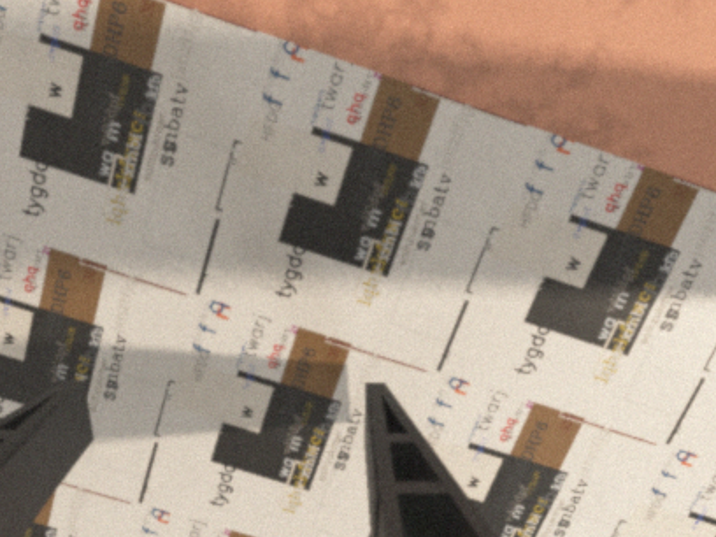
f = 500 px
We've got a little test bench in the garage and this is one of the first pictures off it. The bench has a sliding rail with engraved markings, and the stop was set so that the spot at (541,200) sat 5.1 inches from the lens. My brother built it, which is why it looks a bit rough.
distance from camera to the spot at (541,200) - 5.1 inches
